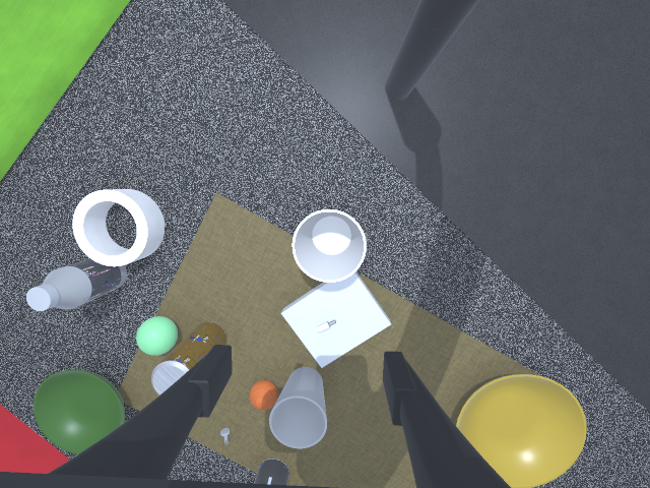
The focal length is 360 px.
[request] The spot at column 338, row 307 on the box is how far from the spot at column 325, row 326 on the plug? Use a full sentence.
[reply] From the spot at column 325, row 326 on the plug to the spot at column 338, row 307 on the box it is 34 mm.
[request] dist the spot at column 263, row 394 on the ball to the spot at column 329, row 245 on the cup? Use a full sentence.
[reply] The distance from the spot at column 263, row 394 on the ball to the spot at column 329, row 245 on the cup is 244 mm.
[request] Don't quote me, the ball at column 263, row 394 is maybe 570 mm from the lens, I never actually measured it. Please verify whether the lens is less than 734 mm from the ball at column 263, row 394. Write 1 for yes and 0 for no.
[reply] 1
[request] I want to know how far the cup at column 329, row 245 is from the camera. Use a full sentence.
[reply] Seen from the camera, the cup at column 329, row 245 lies at a depth of 534 mm.
